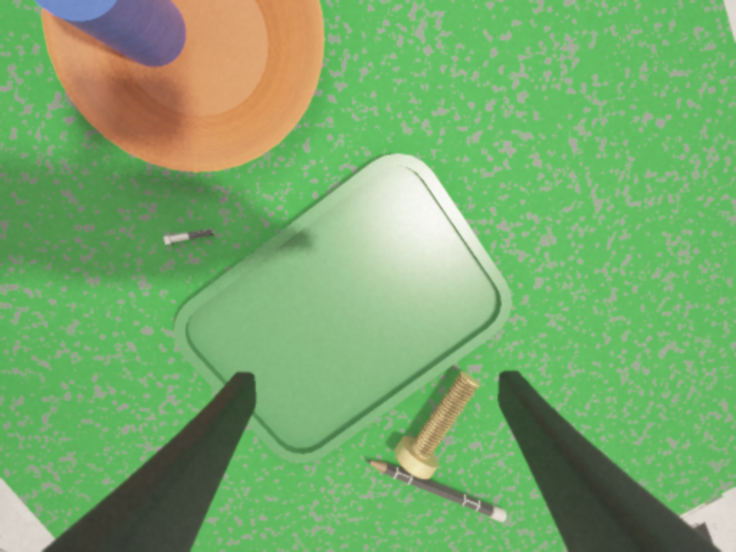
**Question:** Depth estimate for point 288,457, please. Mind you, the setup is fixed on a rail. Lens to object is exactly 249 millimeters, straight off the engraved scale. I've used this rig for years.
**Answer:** That's 249 millimeters.

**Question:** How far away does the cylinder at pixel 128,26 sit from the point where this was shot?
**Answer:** 156 millimeters.

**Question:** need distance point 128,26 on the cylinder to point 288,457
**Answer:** 210 millimeters

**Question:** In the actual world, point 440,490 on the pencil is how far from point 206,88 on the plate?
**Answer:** It comes to 246 millimeters.

